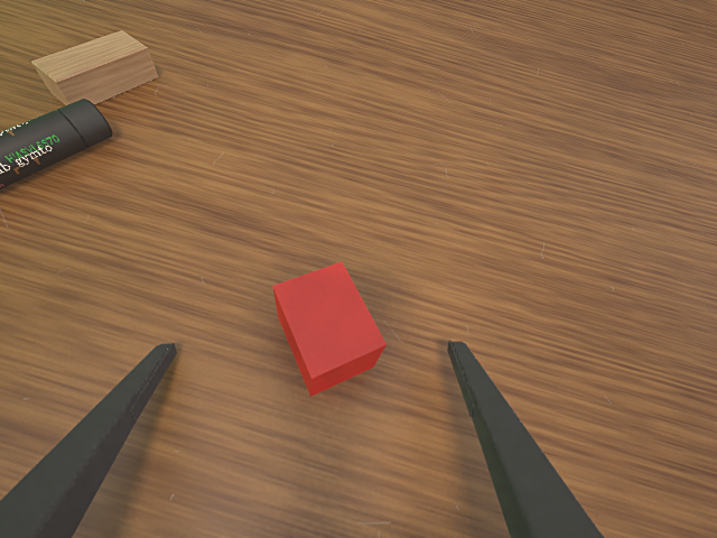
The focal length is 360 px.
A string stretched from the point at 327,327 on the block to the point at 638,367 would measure 133 millimetres.
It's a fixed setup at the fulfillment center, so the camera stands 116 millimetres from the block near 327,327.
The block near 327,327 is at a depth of 116 millimetres.
